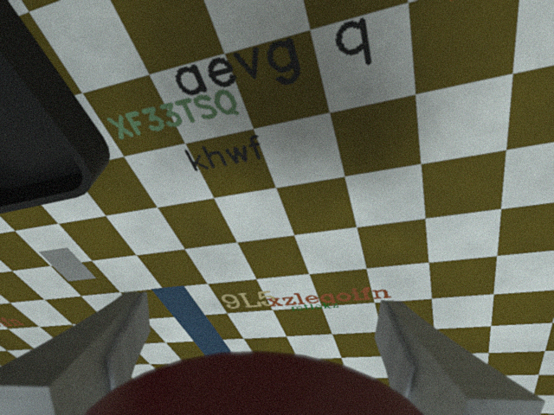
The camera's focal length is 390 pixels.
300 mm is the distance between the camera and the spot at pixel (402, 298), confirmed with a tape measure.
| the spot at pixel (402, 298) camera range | 300 mm. |
